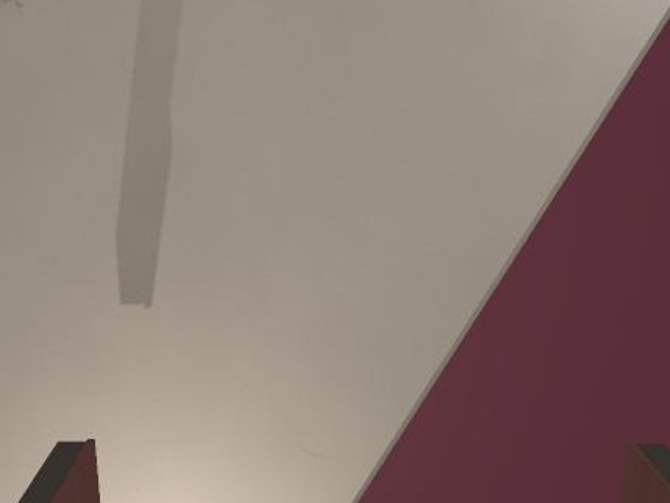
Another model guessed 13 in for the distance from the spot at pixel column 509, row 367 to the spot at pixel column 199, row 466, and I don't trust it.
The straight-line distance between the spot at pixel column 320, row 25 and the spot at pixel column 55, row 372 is 4 in.
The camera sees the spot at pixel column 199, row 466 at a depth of 7 in.
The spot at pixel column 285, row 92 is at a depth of 6 in.
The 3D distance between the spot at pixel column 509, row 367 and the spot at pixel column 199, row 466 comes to 37 in.
